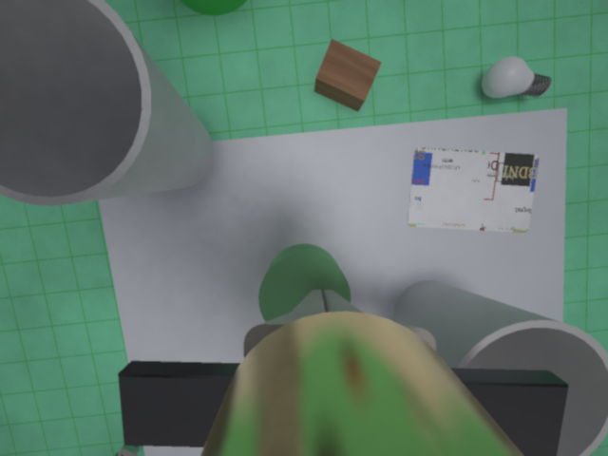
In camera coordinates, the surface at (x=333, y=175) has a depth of 0.166 m.
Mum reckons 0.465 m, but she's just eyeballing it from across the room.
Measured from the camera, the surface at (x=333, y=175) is 0.166 m away.
